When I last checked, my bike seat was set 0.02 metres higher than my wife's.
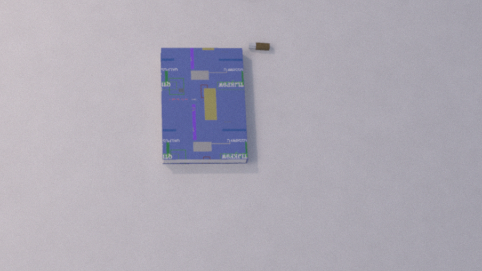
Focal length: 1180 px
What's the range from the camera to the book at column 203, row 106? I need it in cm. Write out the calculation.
True size: about 16.9 cm
Edges: (161, 106), (245, 104)
Apparent size = sqrt((245 - 161)^2 + (106 - 104)^2) = 84 px
Depth = focal length * true size / apparent size = 1180 * 16.9 / 84 = 237.4 cm
